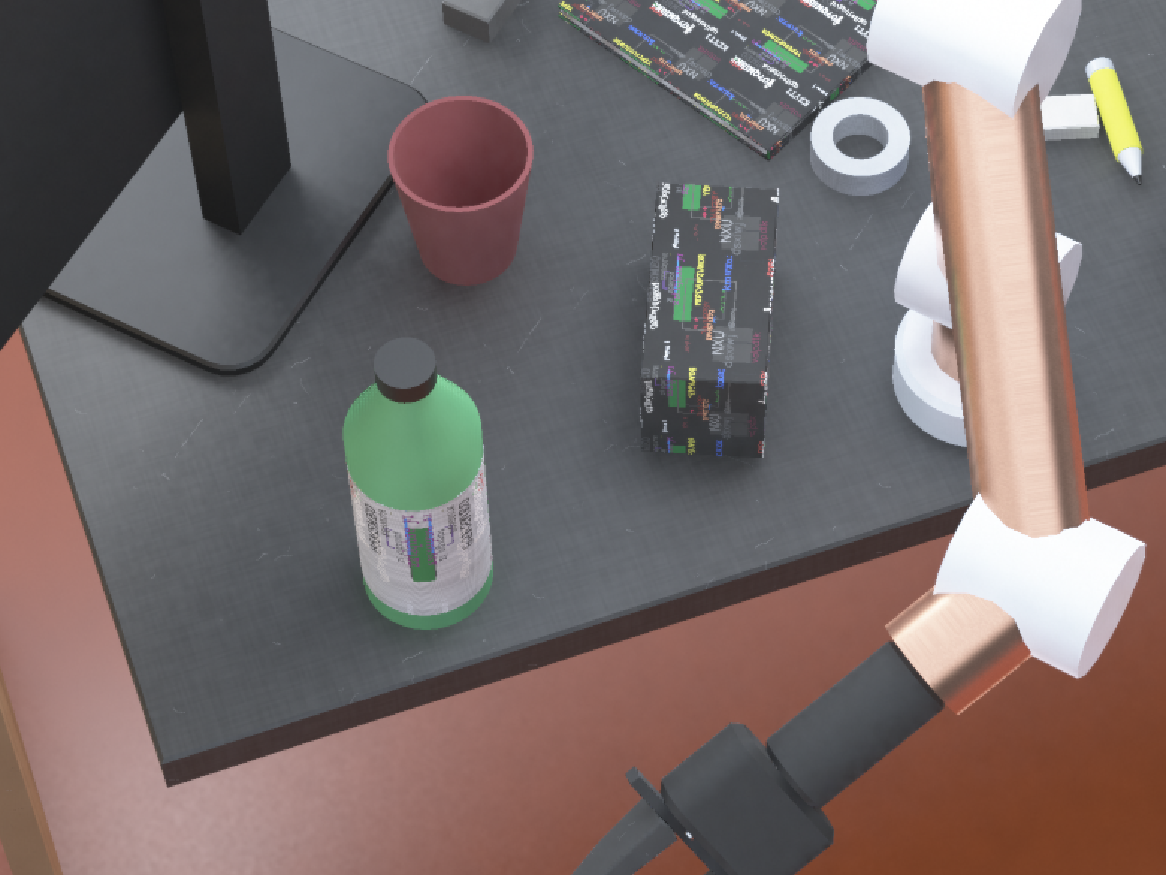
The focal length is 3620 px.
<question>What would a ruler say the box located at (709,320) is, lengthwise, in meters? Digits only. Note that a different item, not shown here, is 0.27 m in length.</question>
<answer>0.15</answer>
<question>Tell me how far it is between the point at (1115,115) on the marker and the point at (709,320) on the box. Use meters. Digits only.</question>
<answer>0.3</answer>
